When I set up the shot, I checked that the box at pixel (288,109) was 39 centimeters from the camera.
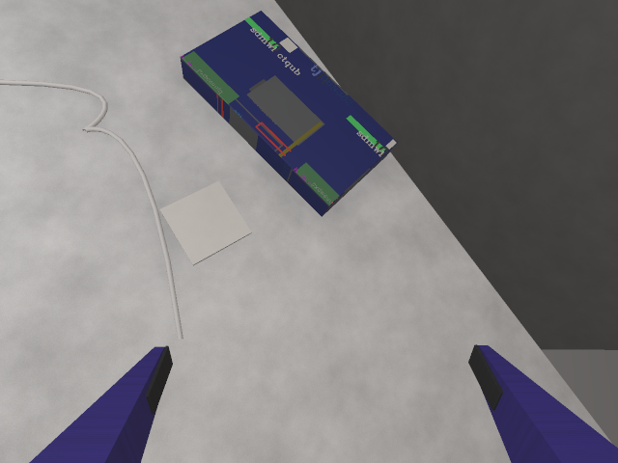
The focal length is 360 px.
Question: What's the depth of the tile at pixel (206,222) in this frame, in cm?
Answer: 36.5

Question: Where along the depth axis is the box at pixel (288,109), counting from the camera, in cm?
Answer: 39

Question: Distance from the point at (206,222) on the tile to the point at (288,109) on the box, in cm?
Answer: 14.9

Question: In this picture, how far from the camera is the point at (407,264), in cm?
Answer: 40.4

